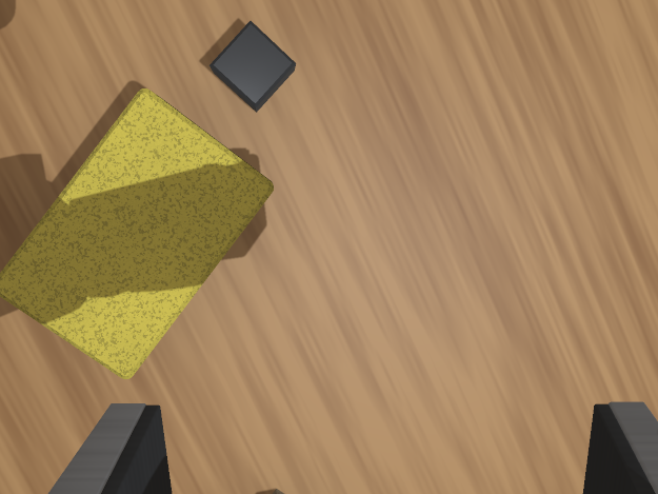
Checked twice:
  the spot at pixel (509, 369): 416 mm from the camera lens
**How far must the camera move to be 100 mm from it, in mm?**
316 mm

